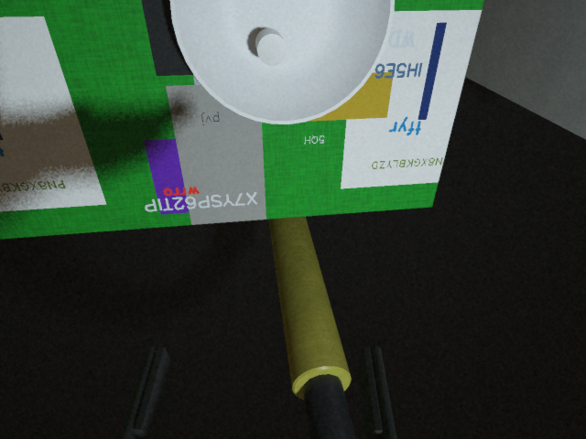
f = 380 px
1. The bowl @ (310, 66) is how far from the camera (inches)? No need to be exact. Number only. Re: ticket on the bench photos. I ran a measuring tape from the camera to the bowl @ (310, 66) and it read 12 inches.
12
